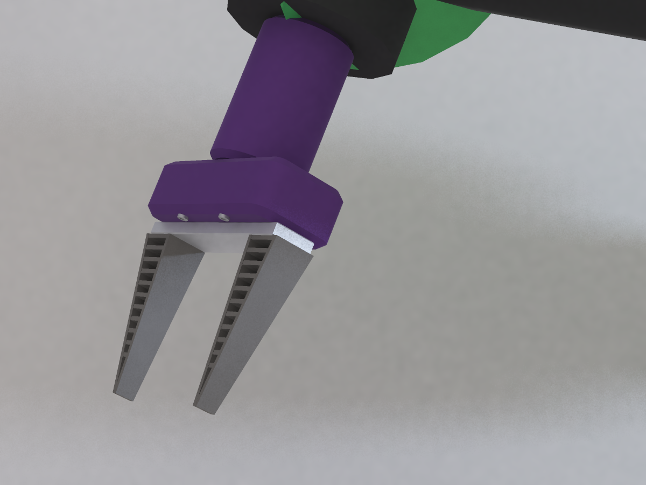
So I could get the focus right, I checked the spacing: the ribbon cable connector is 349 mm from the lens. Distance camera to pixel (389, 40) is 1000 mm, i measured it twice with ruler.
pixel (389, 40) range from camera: 1000 mm
